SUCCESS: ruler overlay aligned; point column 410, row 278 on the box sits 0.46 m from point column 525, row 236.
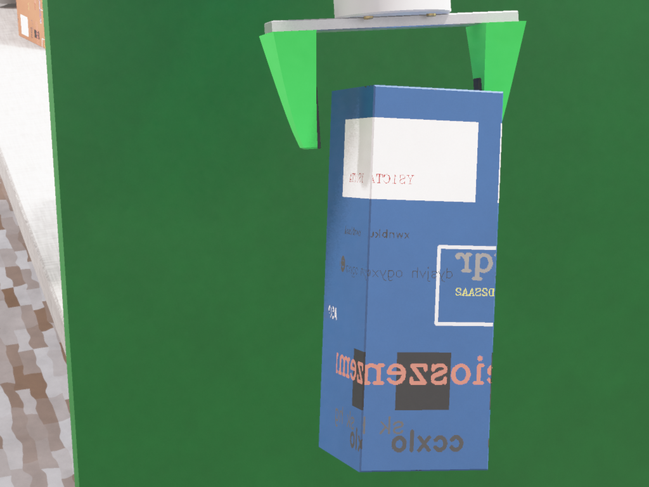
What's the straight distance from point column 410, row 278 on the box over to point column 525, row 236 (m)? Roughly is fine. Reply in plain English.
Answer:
Straight-line distance, point column 410, row 278 on the box to point column 525, row 236: 0.46 m.
